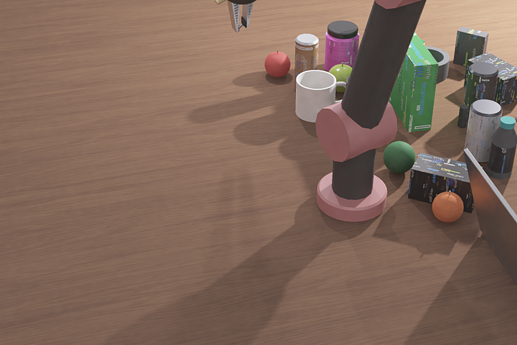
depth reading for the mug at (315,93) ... 2.1 m
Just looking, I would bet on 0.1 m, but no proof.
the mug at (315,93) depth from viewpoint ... 2.1 m
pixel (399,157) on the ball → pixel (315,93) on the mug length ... 0.3 m
